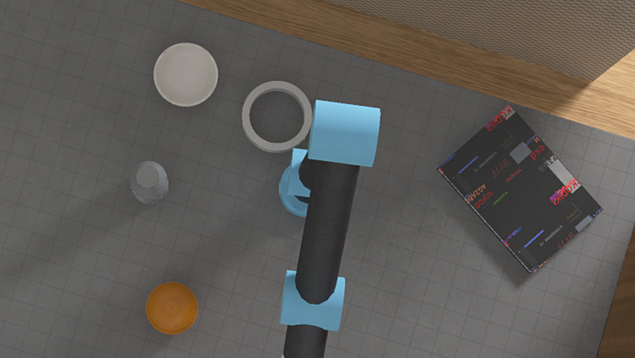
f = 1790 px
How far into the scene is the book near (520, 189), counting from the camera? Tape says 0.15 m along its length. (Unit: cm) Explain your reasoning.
Actual span: about 15.0 cm (as stated)
Edges: (473, 137), (567, 242)
Apparent span = sqrt((567 - 473)^2 + (242 - 137)^2) = 141 px
Distance = focal length * actual span / apparent span = 1790 * 15.0 / 141 = 190.4 cm
